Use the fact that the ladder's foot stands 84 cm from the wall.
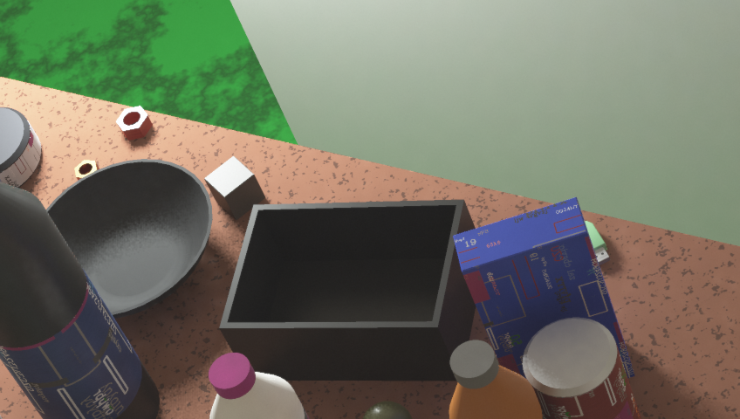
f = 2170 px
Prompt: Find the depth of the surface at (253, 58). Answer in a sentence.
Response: The range from the camera to the surface at (253, 58) is 321 cm.

